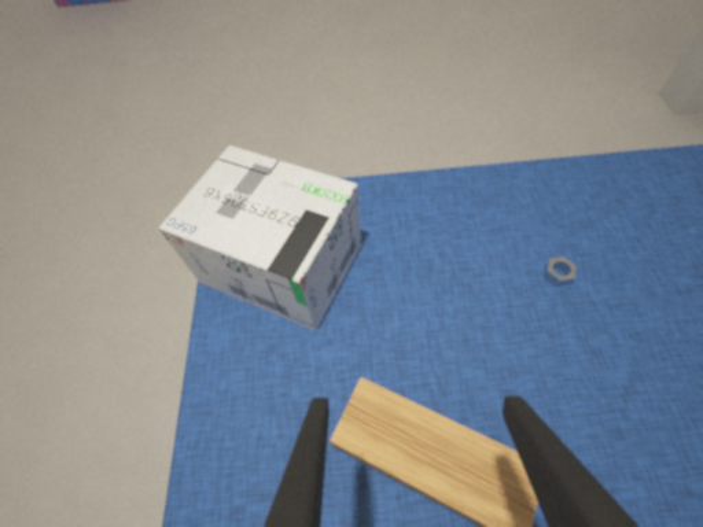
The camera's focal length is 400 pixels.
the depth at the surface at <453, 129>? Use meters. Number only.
1.328
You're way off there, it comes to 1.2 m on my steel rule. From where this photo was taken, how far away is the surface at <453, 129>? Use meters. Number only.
1.2
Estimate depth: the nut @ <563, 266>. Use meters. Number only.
0.278
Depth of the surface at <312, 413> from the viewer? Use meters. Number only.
0.122
